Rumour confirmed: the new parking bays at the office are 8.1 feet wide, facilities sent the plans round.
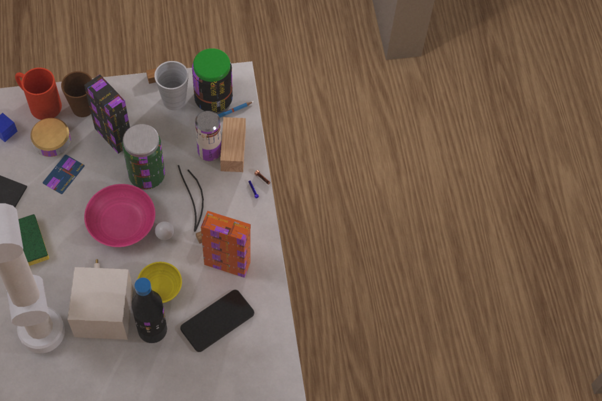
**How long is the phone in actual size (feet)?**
~0.5 feet

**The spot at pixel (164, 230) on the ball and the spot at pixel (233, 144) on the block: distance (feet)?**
~0.8 feet

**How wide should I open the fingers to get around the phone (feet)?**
~0.2 feet

